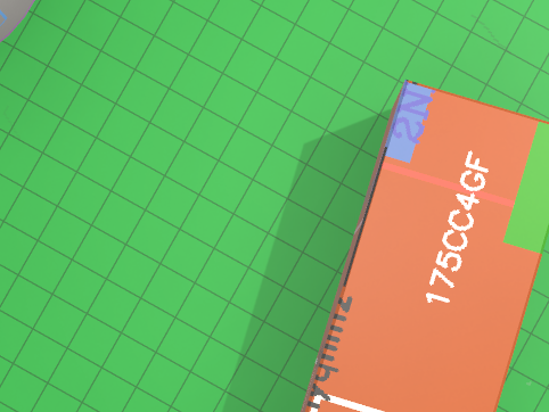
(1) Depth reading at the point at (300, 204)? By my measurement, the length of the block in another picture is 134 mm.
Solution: Approximately 321 mm.
